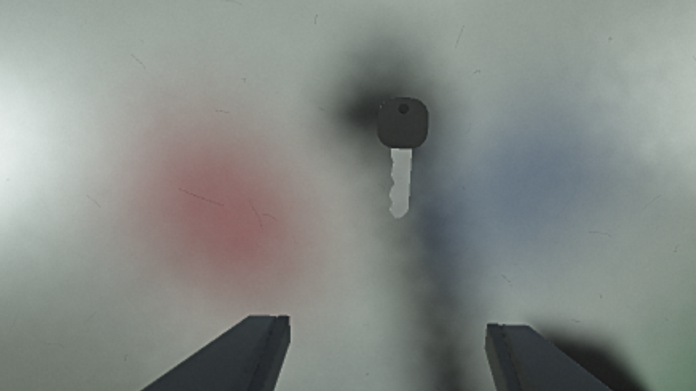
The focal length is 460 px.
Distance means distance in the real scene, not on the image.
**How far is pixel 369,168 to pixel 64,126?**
12.2 cm

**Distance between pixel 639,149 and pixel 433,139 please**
8 cm

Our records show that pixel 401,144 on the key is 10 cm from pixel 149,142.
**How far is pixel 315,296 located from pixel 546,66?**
13.3 cm

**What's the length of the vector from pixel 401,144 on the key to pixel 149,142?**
10 cm

